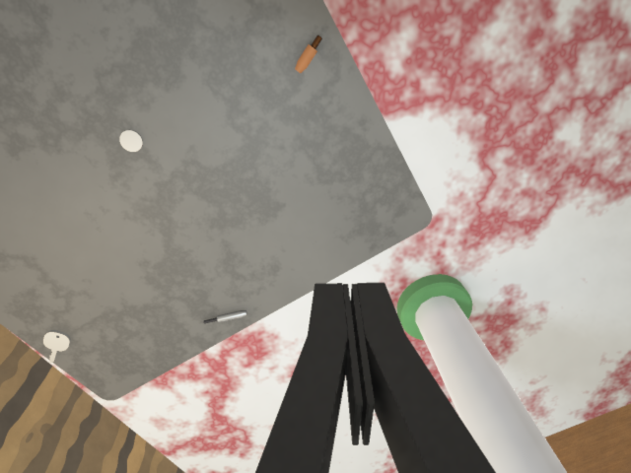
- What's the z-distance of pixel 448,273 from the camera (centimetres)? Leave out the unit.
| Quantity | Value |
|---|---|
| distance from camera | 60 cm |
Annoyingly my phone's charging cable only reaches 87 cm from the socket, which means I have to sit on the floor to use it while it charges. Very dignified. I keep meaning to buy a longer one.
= 60
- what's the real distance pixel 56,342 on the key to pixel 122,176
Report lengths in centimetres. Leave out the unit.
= 29.2
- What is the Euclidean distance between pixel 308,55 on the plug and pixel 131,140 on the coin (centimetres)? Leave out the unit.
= 22.8
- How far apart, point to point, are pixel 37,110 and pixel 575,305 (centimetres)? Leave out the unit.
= 81.2
